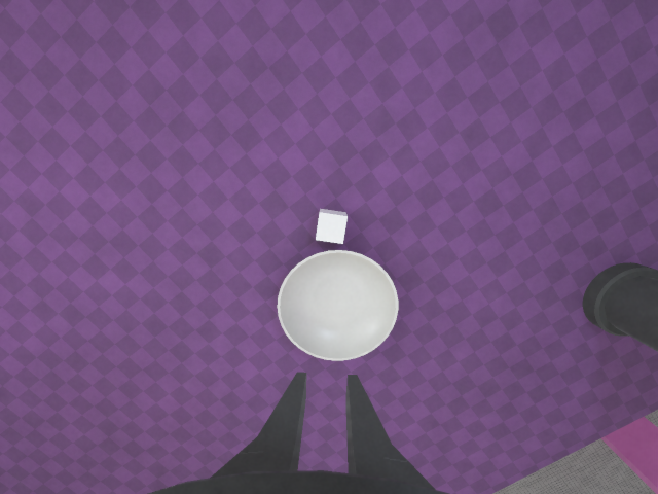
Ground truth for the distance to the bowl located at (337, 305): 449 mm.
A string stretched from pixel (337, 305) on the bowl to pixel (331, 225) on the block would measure 135 mm.
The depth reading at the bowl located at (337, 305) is 449 mm.
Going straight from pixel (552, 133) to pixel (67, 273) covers 725 mm.
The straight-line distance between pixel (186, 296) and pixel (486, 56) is 533 mm.
